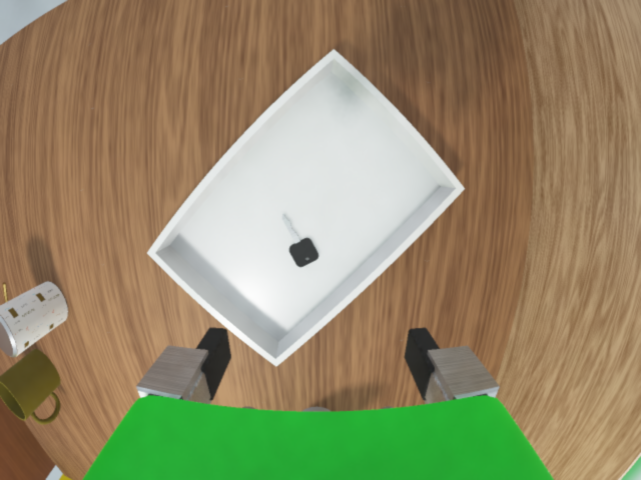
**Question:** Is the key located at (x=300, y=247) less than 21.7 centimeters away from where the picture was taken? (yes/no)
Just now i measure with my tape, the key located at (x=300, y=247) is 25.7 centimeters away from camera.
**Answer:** no

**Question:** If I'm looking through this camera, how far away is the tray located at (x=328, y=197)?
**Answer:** roughly 25.2 centimeters

